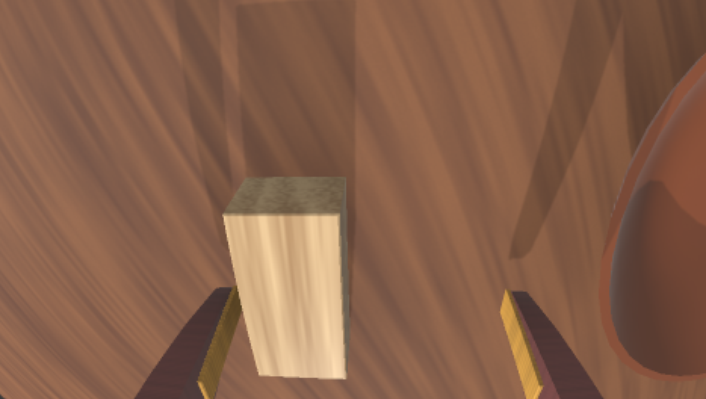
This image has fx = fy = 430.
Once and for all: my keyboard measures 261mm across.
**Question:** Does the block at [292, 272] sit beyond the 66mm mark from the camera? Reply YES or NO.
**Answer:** YES

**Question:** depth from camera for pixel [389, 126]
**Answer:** 104mm

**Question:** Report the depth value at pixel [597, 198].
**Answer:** 109mm

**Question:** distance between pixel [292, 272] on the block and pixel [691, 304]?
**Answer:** 134mm

